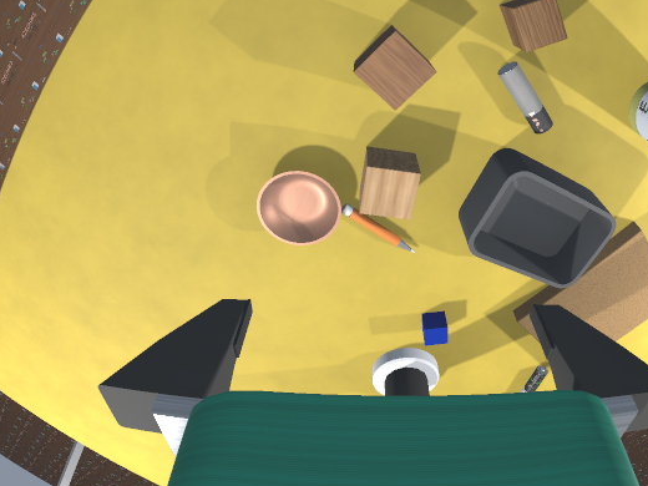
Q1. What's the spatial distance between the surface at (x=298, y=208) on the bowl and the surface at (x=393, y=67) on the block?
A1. 0.181 meters

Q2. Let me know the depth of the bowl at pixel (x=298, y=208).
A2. 0.457 meters

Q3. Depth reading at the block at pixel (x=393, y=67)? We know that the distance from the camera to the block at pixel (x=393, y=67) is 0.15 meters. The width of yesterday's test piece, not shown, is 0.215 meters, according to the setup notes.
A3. 0.15 meters

